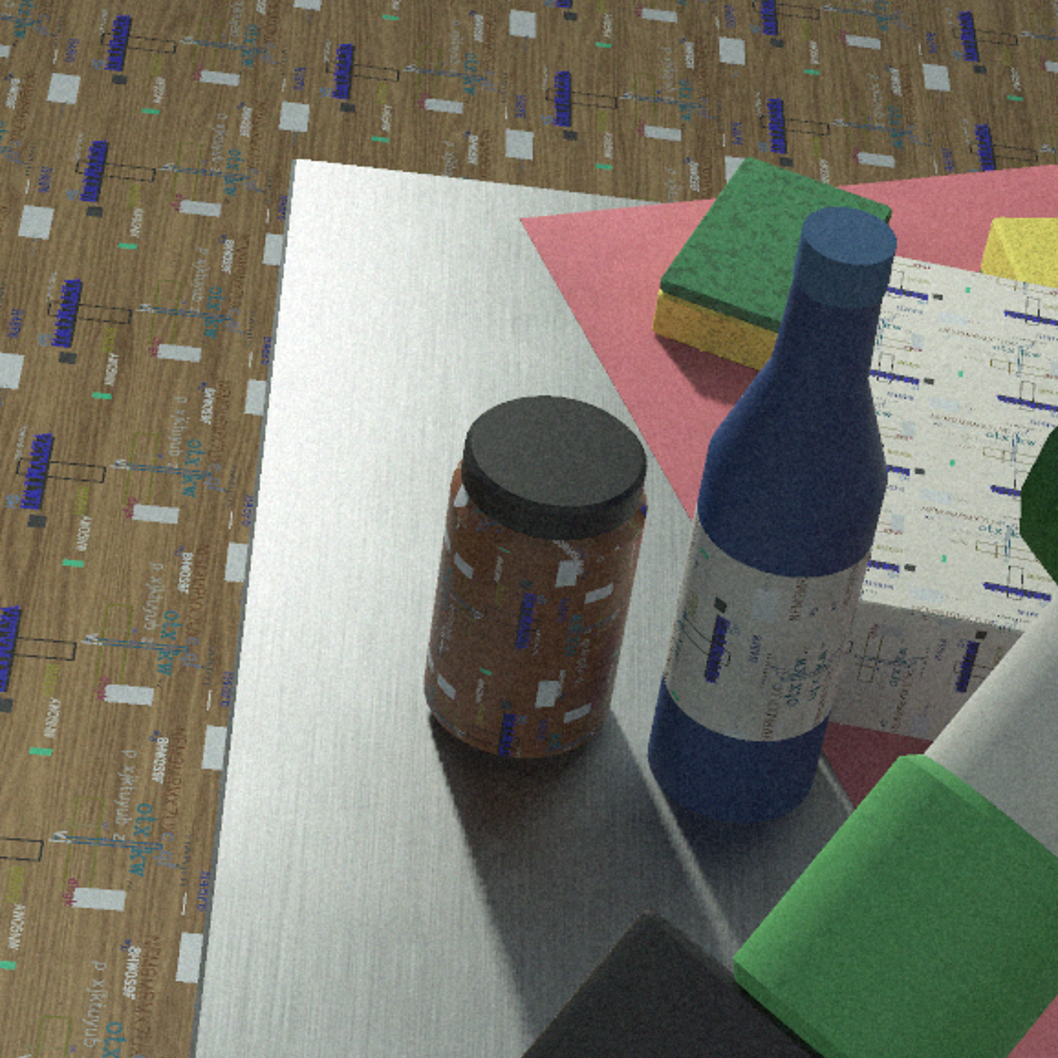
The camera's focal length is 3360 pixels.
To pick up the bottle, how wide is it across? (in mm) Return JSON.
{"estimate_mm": 58}
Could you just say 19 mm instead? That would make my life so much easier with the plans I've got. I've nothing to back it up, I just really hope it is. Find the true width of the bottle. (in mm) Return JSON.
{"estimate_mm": 58}
